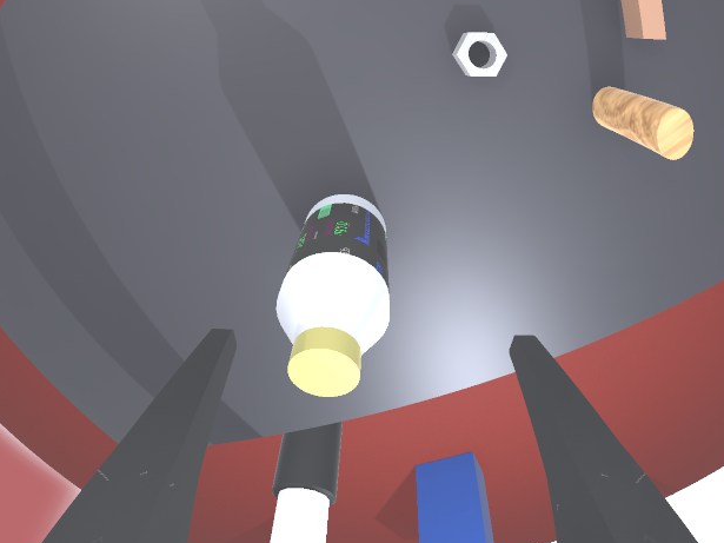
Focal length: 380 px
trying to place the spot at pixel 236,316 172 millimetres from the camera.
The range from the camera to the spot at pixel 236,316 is 303 millimetres.
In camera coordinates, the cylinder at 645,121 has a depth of 149 millimetres.
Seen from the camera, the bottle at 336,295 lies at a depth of 163 millimetres.
